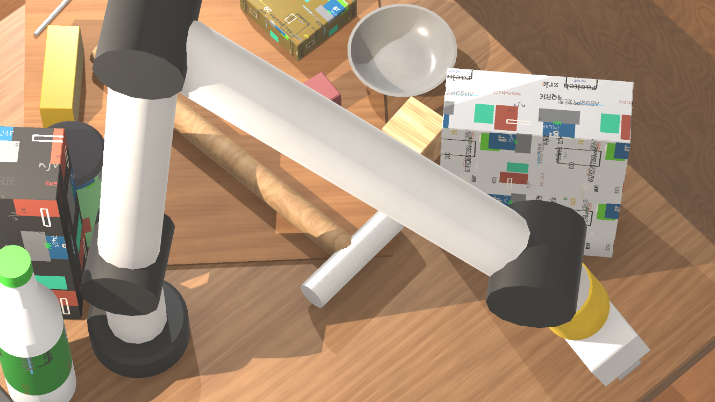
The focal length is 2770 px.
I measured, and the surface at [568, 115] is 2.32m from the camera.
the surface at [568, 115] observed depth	2.32m
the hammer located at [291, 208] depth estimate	2.48m
